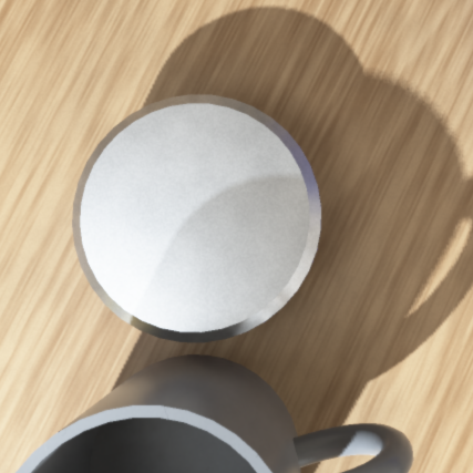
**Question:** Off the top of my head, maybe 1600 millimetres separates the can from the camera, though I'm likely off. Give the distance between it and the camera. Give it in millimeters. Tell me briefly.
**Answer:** Along the camera's viewing axis, the can is 233 millimetres out.

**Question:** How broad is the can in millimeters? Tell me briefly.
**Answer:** The physical width of the can comes out to 84 millimetres.

